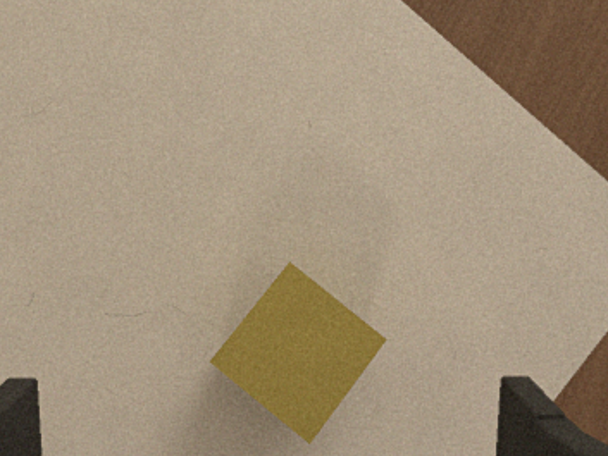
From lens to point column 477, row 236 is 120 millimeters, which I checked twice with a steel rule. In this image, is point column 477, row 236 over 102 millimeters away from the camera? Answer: Yes
